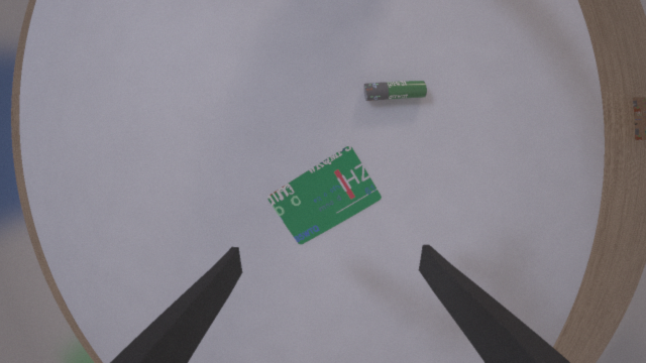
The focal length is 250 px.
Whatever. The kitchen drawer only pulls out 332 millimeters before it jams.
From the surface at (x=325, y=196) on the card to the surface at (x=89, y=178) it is 323 millimeters.
